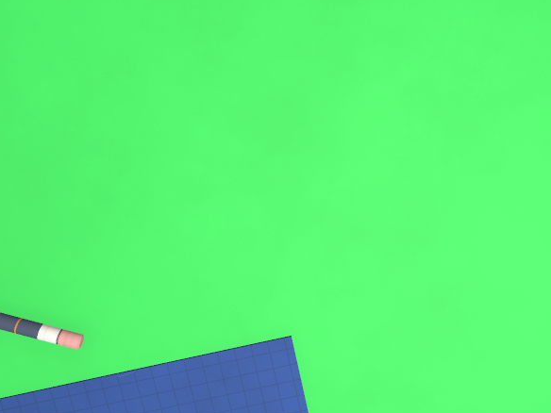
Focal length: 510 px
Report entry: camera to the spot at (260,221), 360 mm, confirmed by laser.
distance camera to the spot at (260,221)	360 mm
